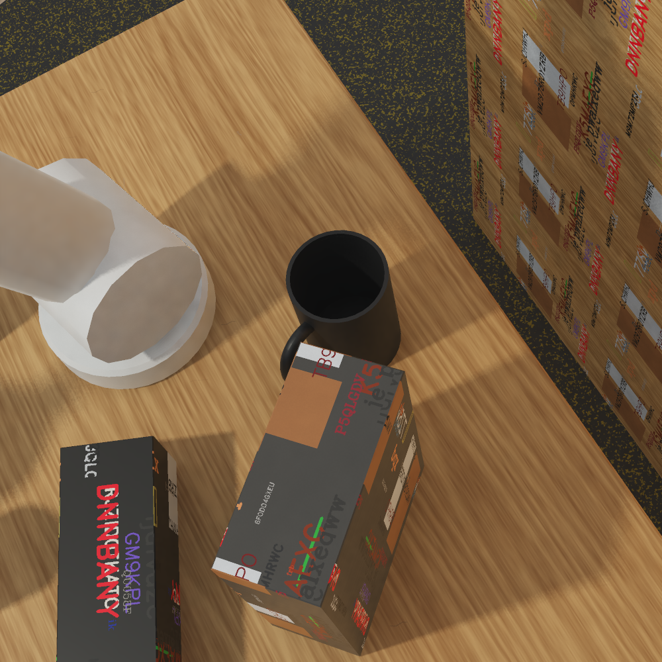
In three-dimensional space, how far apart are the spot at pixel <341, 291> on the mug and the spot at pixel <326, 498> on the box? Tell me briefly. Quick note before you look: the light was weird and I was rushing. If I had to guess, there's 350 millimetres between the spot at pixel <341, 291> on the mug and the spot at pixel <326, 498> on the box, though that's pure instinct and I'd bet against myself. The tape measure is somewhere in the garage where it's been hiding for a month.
Close to 282 millimetres.
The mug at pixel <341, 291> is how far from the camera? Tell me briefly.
About 887 millimetres from the camera.
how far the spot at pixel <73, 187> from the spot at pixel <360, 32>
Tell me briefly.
Somewhere around 1243 millimetres.
